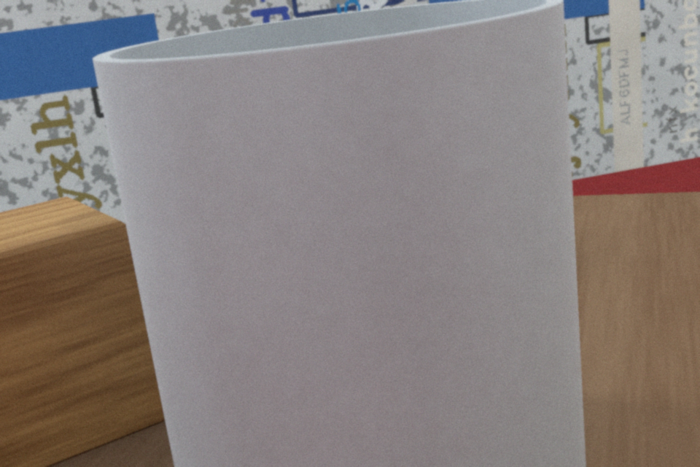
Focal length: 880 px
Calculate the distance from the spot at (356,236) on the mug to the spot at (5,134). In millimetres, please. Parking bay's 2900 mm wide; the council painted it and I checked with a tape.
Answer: 535 mm
